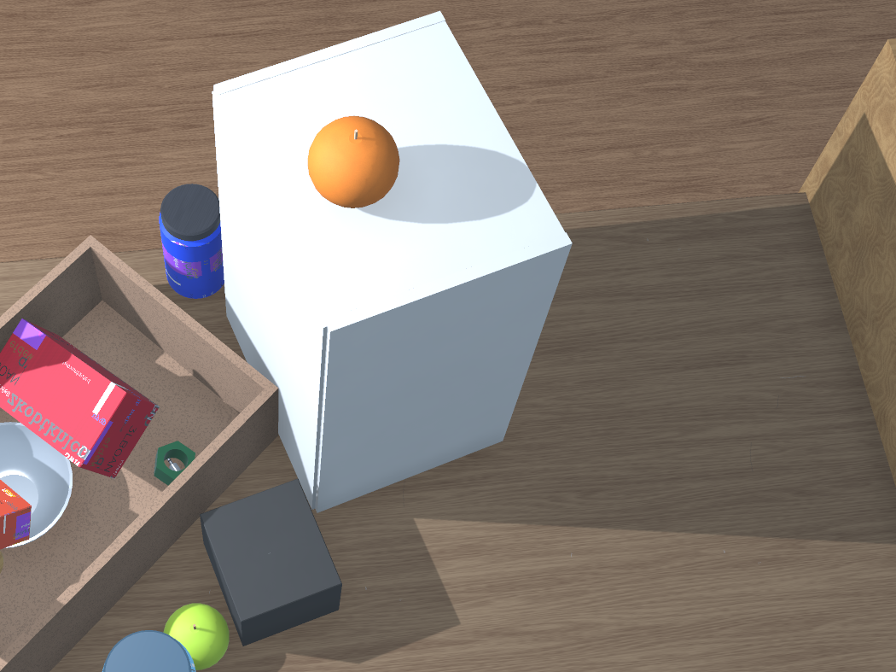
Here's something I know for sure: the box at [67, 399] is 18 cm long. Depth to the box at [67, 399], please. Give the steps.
Real size = 18.0 cm (as stated)
Endpoints: (0, 352), (134, 447)
Size in pixels = sqrt((134 - 0)**2 + (447 - 352)**2) = 164 px
Focal length ~ 1500 px
Depth = focal length * real size / size in pixels = 1500 * 18.0 / 164 = 164.6 cm
